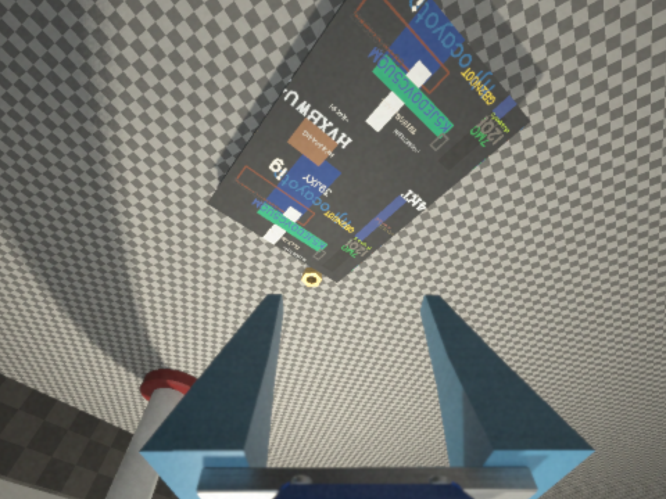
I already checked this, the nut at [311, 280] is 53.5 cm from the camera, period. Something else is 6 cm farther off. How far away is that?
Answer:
59.5 cm
